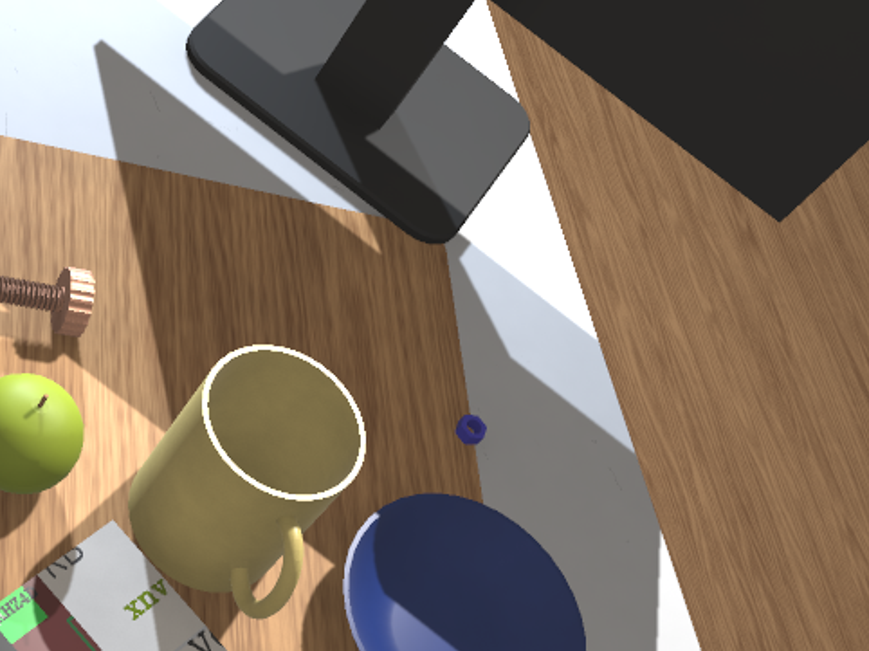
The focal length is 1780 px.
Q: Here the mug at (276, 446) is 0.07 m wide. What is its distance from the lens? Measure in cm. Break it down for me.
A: Real size: about 7.0 cm (as stated)
Endpoints: (168, 429), (321, 511)
Size in the image = sqrt((321 - 168)^2 + (511 - 429)^2) = 174 px
Depth = focal length * real size / size in the image = 1780 * 7.0 / 174 = 71.6 cm
